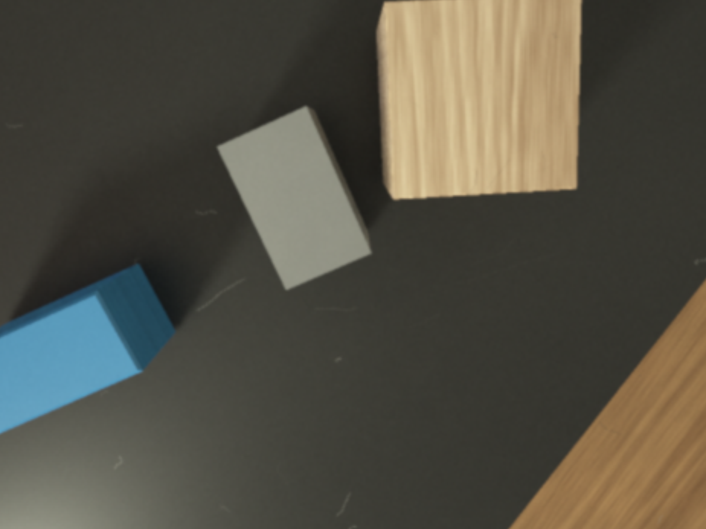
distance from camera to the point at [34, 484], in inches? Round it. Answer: 10 inches
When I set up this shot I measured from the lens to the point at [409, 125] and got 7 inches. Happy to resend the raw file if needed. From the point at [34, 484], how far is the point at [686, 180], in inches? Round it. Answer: 12 inches
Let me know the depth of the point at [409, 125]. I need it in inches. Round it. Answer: 7 inches
